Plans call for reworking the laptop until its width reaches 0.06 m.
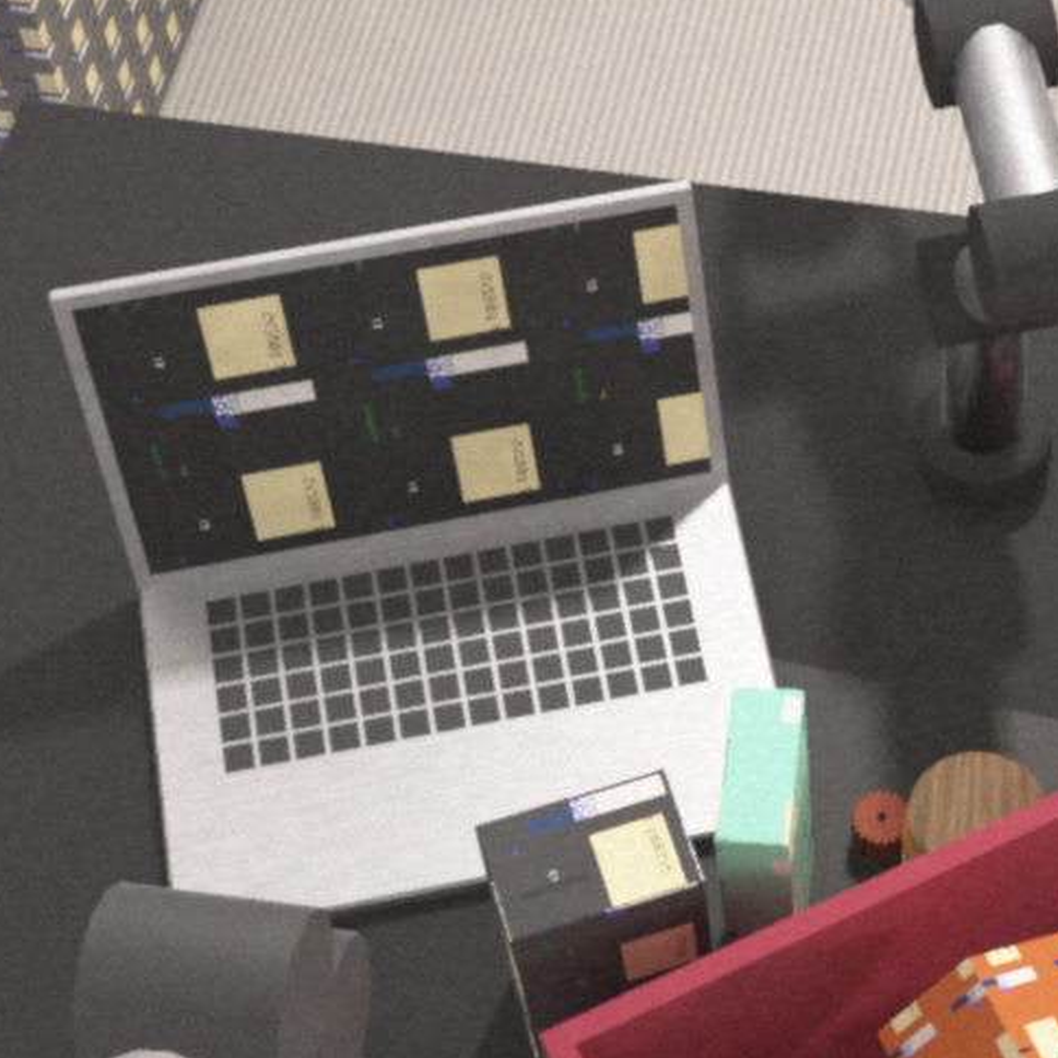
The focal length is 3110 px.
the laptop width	0.33 m
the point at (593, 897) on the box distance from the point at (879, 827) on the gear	0.23 m
